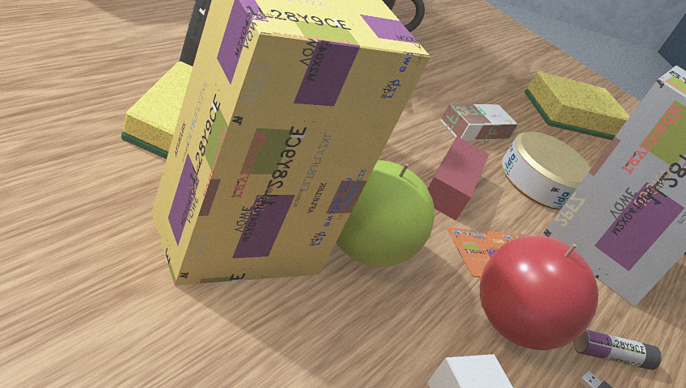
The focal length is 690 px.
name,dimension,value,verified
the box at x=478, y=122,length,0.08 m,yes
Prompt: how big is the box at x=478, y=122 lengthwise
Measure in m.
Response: You said it's 0.08 meters.

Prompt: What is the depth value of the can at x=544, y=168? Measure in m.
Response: 0.634 meters.

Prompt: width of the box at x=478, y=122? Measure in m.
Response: 0.04 meters wide.

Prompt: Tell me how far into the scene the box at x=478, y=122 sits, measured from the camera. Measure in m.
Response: 0.684 meters.

